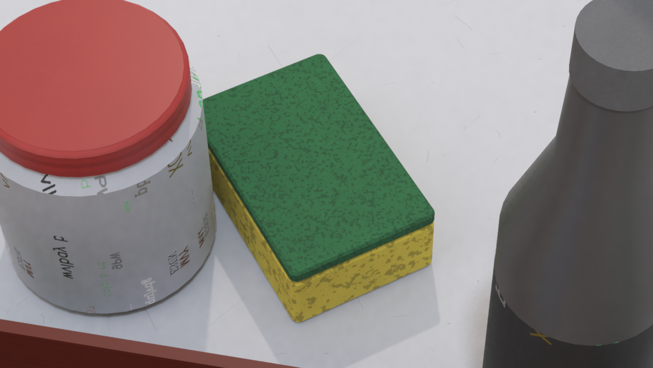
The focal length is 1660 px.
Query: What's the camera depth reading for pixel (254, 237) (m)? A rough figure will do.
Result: 0.68 m
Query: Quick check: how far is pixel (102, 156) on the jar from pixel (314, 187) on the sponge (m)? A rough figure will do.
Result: 0.11 m
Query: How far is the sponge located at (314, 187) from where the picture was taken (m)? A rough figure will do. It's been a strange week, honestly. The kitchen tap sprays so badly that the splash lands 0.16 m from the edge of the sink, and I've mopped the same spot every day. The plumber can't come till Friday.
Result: 0.68 m
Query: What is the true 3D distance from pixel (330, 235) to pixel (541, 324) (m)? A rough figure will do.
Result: 0.15 m
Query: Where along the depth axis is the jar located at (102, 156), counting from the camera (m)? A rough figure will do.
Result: 0.6 m
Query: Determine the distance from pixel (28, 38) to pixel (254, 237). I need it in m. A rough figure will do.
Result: 0.12 m
